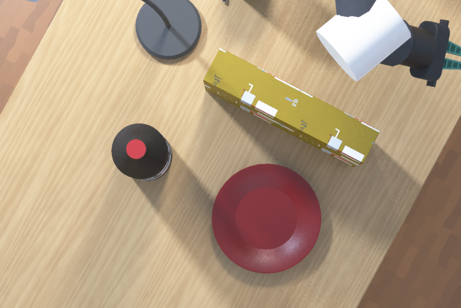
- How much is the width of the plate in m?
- 0.19 m
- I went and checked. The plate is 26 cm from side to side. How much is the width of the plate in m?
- 0.26 m
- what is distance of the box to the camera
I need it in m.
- 3.4 m
